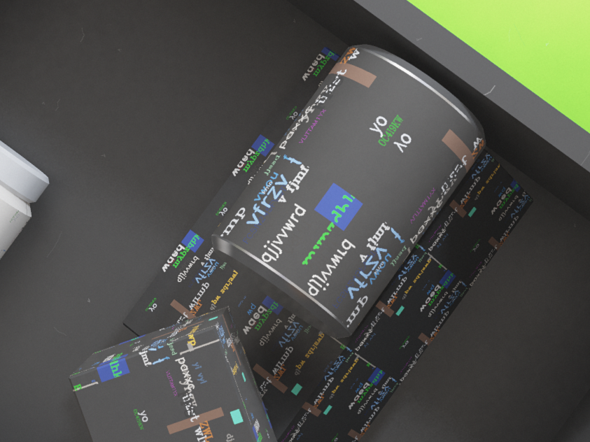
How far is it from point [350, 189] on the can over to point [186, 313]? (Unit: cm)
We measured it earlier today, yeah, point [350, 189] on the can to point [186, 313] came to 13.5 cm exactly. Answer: 13.5 cm
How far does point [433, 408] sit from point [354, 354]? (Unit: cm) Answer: 11.3 cm
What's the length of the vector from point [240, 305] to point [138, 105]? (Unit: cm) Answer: 13.8 cm
